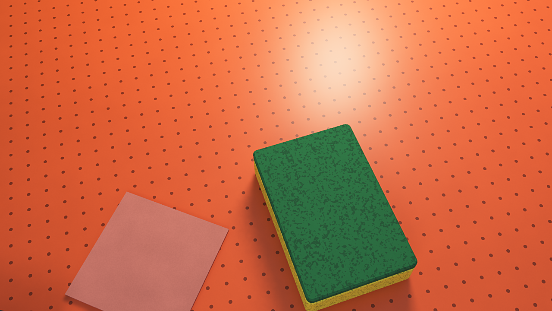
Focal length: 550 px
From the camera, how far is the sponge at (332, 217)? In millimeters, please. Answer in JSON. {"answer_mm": 351}
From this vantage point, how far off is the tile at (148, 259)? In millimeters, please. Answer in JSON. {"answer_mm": 364}
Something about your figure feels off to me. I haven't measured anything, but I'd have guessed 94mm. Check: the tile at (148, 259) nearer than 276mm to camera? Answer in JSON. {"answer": false}
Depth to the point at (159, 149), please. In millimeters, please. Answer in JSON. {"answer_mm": 411}
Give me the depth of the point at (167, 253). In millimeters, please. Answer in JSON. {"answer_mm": 366}
